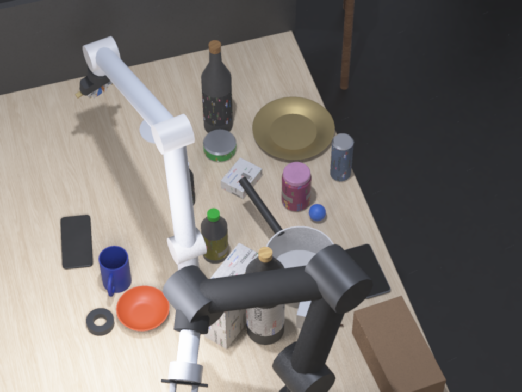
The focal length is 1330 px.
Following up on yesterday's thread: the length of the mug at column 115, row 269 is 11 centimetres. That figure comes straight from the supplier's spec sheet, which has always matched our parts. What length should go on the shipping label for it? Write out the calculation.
True size = 11.0 cm (given)
So the length is 11.0 cm.
